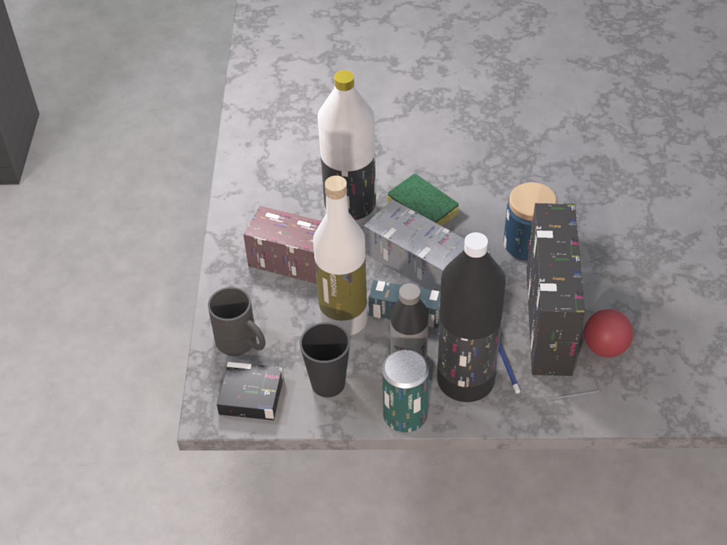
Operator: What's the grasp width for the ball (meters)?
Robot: 0.07 m.
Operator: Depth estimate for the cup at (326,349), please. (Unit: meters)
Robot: 1.72 m.
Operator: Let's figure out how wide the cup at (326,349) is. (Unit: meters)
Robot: 0.06 m.
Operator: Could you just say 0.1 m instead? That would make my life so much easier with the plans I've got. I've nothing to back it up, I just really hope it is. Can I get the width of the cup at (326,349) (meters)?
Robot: 0.06 m.
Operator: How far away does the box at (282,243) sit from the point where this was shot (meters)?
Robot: 1.82 m.
